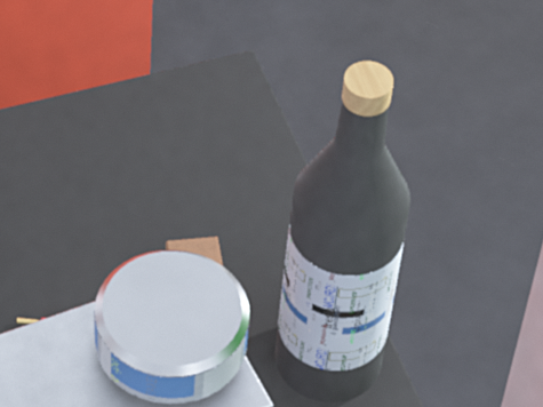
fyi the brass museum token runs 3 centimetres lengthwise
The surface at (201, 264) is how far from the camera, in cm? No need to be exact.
130 centimetres
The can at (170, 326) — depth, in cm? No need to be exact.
127 centimetres
